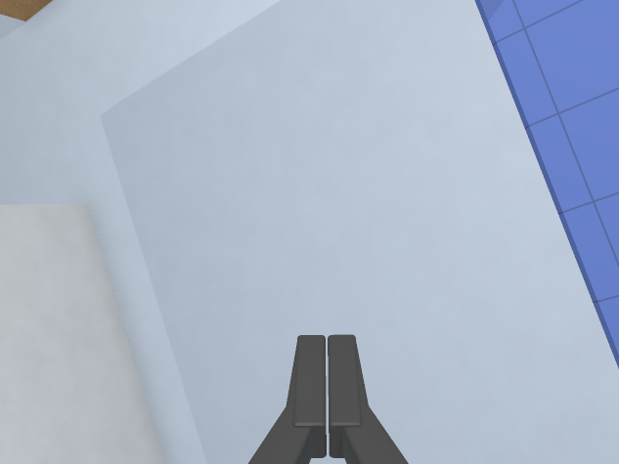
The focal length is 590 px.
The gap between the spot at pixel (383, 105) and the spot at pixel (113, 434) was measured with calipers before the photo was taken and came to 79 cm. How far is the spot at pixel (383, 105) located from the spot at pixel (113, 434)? 79 cm
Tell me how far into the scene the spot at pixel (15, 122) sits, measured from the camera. 137.9 cm
